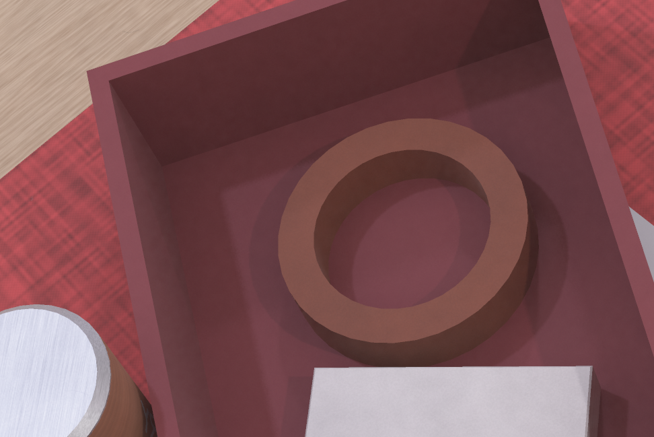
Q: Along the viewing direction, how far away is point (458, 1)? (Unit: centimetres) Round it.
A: Roughly 107 centimeters.
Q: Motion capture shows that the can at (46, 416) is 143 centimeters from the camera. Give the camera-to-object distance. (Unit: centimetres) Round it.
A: It's 143 centimeters away.
